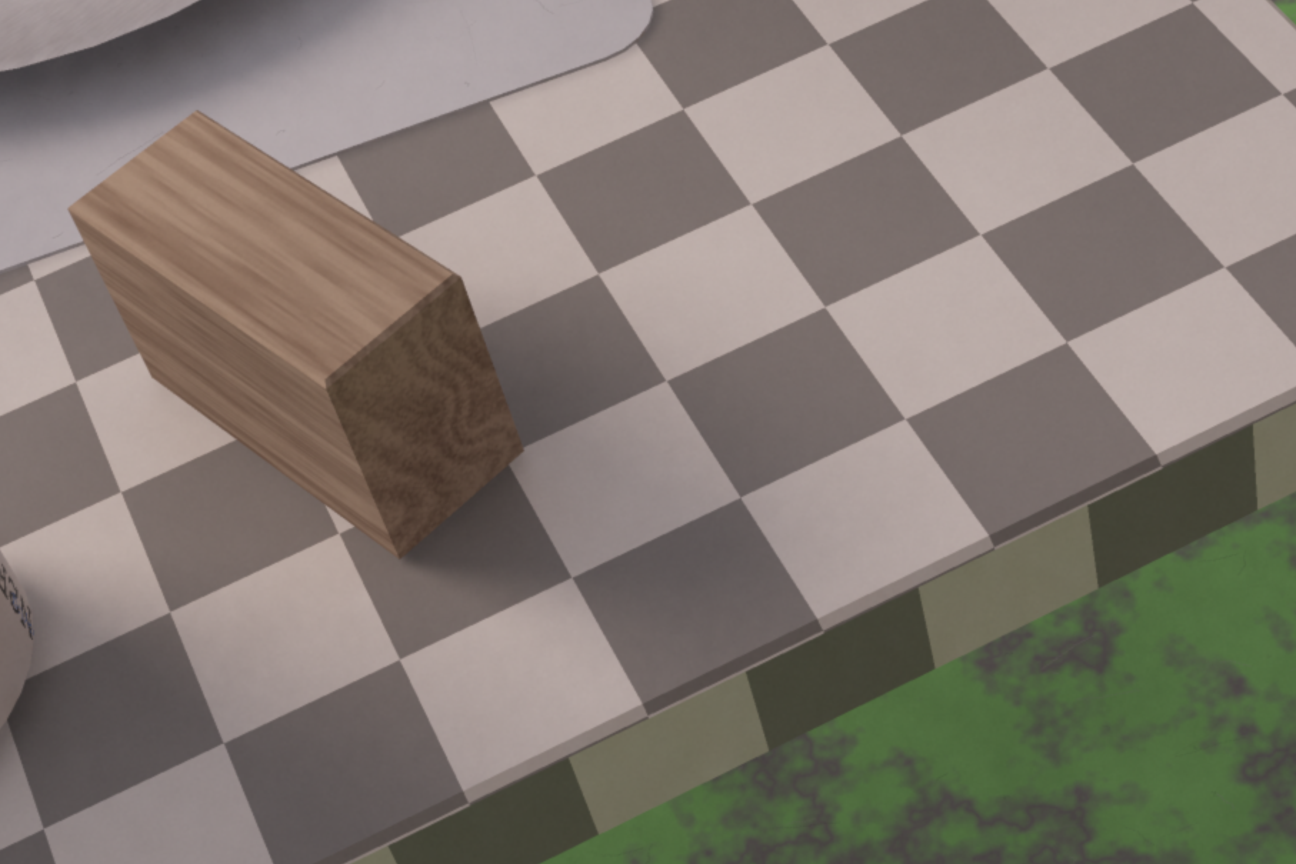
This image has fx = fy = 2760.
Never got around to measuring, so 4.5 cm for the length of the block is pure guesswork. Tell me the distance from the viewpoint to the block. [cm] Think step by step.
Real size ≈ 9.2 cm
Edges: (106, 180), (500, 469)
Apparent size = √((500 − 106)² + (469 − 180)²) = 489 px
Depth = focal length × real size / apparent size = 2760 × 9.2 / 489 = 51.9 cm
